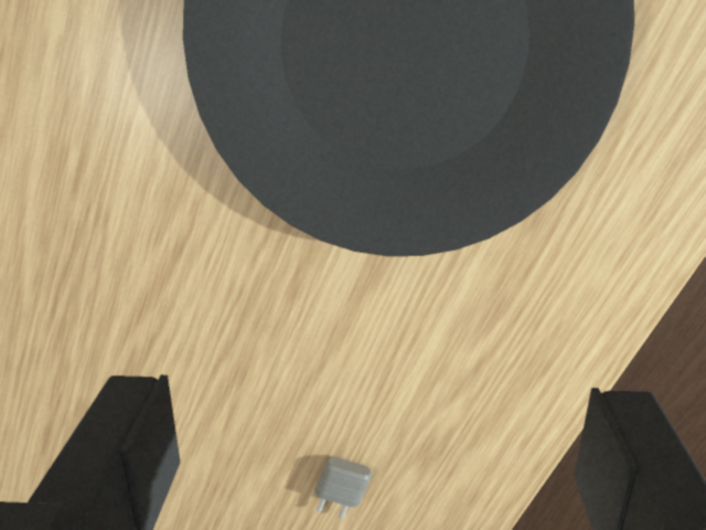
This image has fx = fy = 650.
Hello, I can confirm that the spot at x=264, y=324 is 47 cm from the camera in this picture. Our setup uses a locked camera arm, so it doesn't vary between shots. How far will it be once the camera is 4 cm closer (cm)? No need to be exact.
43 cm
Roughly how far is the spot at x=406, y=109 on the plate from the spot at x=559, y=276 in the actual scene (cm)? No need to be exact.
16 cm
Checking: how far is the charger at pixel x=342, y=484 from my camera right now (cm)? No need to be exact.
51 cm
